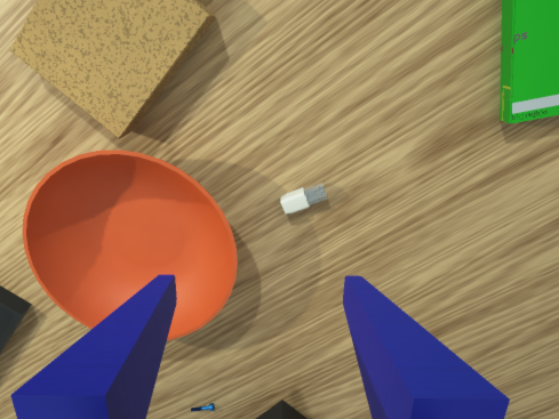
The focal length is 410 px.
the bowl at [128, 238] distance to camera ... 0.34 m
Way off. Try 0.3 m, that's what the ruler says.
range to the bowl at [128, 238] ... 0.3 m
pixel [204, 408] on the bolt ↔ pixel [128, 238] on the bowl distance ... 0.18 m
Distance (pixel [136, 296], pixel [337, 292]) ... 0.21 m
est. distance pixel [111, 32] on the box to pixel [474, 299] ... 0.31 m
